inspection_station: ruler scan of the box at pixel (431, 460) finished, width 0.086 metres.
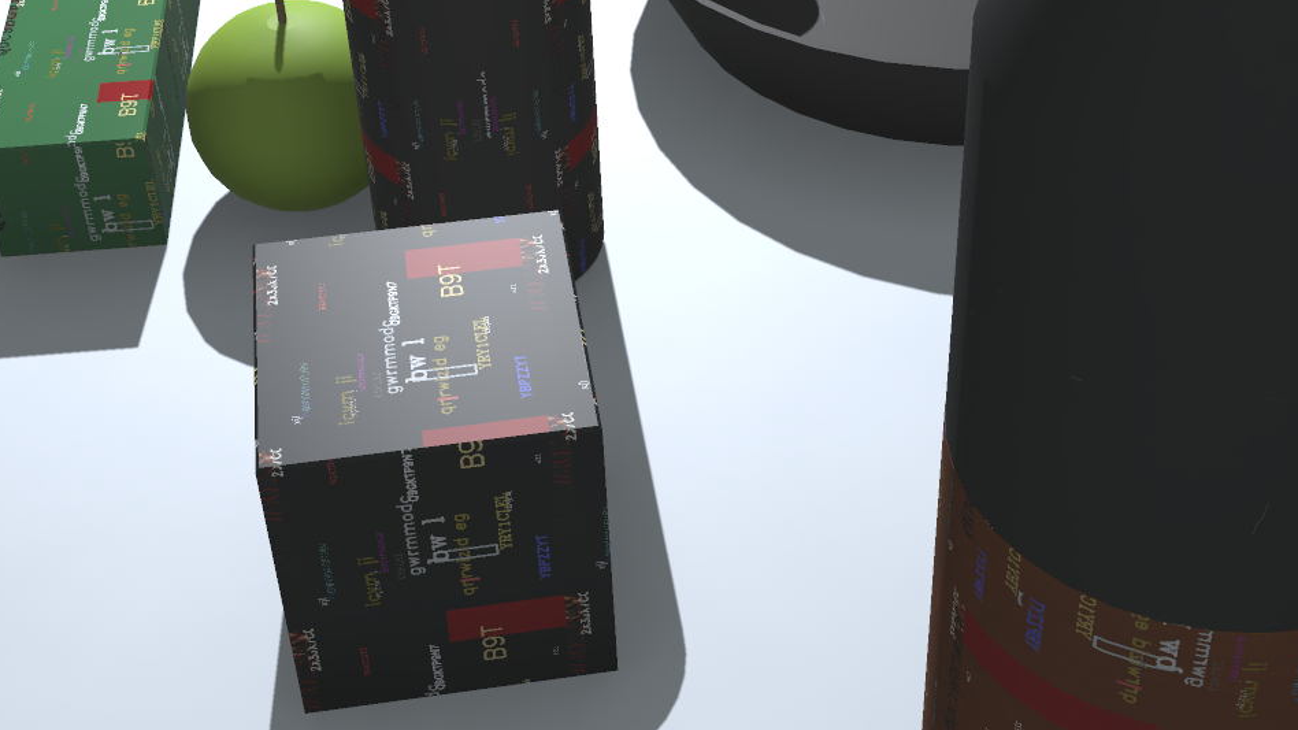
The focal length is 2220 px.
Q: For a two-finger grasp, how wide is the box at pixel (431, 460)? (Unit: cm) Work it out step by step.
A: Physical size ≈ 8.6 cm (from the question)
There's nothing to calculate: the width is 8.6 cm.
